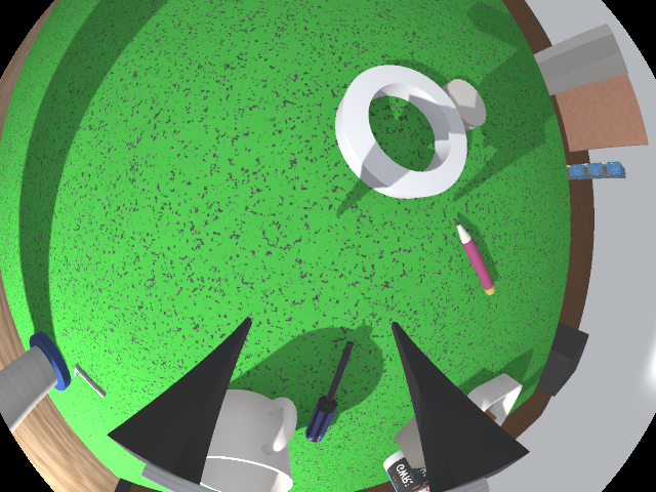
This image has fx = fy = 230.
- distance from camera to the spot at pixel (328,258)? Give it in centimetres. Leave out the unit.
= 17.5
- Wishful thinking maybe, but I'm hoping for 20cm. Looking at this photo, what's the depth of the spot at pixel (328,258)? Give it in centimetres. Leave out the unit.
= 17.5
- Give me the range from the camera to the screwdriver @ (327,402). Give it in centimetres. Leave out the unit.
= 17.7
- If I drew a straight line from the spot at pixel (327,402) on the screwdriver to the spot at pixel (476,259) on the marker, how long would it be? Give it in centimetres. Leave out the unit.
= 19.5
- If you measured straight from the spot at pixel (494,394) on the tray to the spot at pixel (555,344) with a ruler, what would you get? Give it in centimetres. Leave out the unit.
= 115.9
